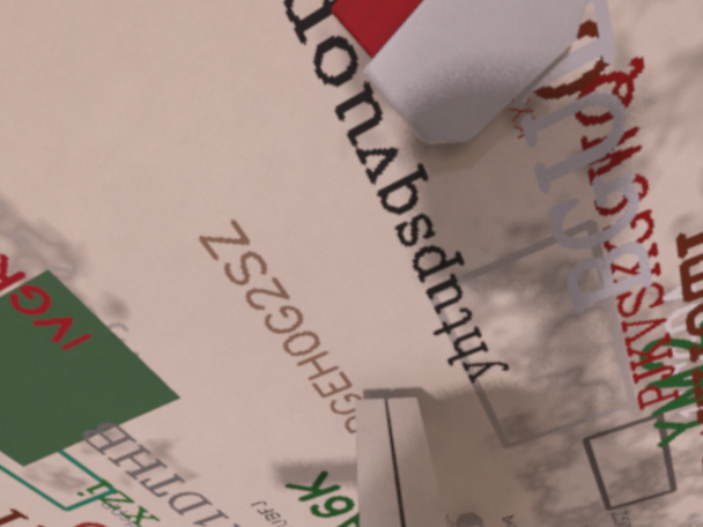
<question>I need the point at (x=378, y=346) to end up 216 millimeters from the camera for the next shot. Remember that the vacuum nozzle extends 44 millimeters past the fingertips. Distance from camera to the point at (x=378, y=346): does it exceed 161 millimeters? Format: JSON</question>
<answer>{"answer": false}</answer>
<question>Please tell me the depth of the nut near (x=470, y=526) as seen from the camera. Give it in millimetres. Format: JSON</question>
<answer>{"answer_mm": 143}</answer>
